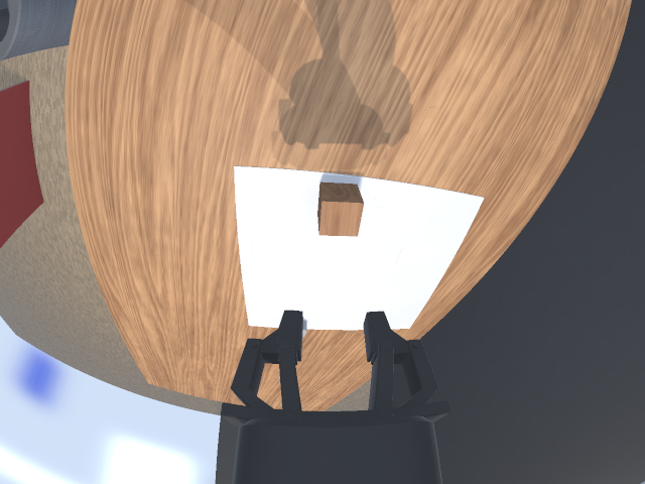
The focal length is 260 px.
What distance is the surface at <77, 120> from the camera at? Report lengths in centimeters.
16.5

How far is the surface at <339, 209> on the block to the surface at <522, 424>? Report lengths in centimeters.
59.6

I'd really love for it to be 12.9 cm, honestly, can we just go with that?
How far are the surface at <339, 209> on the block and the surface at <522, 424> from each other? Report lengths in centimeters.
59.6

